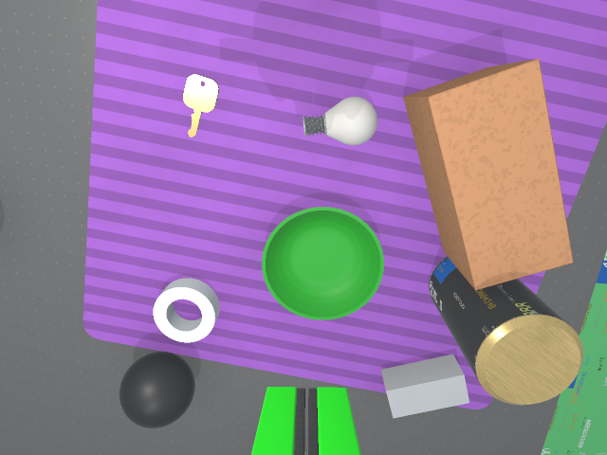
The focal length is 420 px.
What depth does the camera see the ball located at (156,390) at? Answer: About 35 cm
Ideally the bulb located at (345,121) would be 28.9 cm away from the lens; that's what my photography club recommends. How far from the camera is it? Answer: About 30.3 cm
